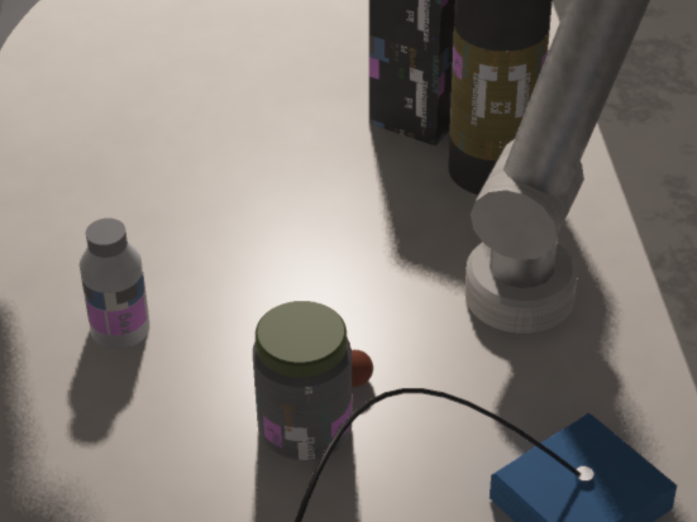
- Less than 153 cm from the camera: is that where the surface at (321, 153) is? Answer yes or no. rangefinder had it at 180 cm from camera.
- No.
